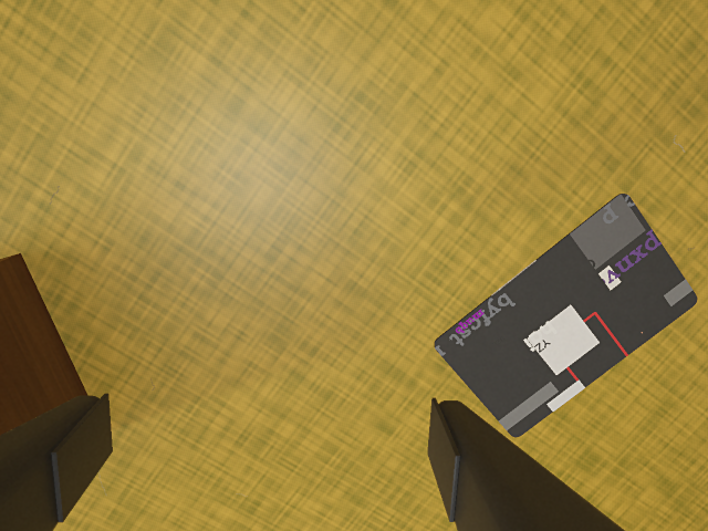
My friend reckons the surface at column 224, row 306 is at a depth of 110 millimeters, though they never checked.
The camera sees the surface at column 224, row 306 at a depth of 179 millimeters.
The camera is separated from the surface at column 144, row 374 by 183 millimeters.
